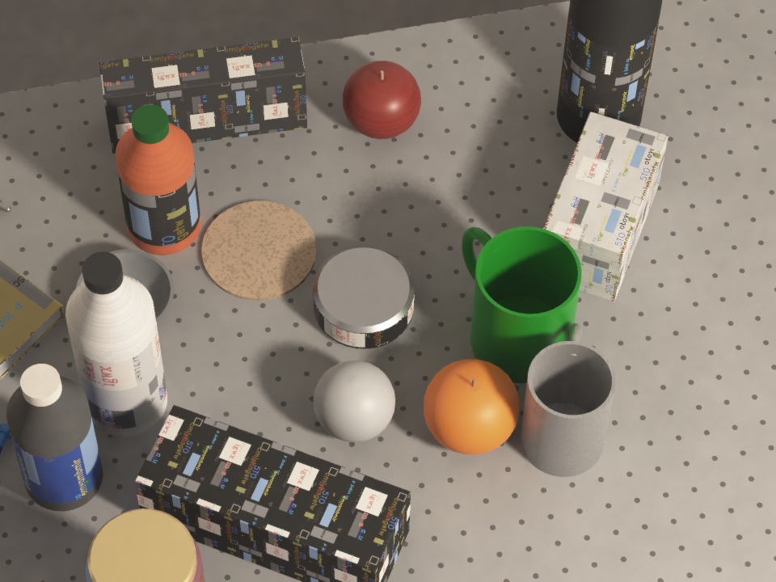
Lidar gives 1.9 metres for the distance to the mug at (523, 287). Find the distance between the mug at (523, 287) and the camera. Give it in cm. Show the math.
Distance from the camera = 190.0 cm (given)
Answer: 190.0 cm
